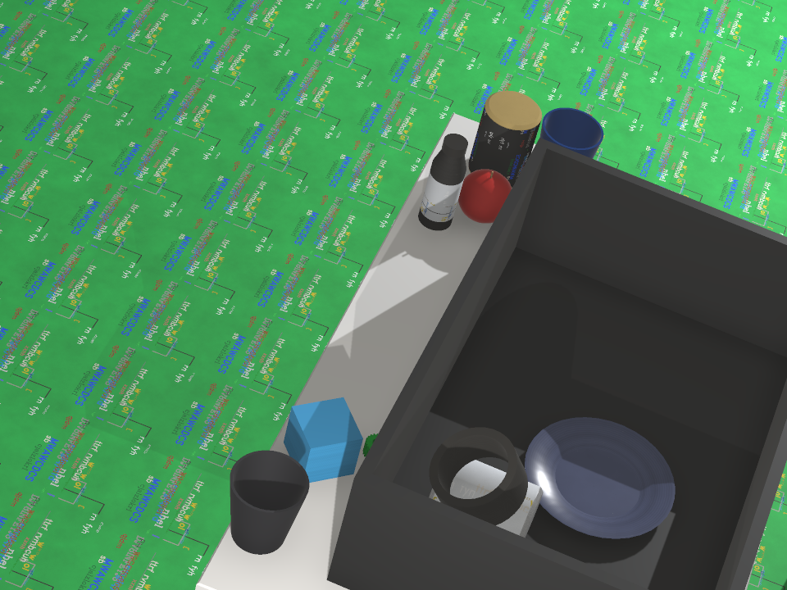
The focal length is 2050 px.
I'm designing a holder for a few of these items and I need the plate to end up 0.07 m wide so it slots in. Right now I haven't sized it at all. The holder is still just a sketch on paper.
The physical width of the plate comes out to 0.17 m.
